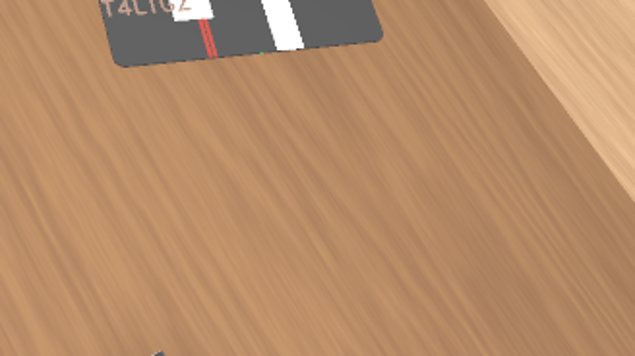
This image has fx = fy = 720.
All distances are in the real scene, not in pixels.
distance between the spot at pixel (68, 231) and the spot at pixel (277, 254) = 5 centimeters
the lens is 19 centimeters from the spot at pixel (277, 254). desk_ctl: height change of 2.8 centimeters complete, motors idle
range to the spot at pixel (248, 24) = 21 centimeters
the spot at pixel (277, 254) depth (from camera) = 19 centimeters
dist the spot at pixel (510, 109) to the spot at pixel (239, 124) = 9 centimeters
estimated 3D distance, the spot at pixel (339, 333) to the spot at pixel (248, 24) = 9 centimeters
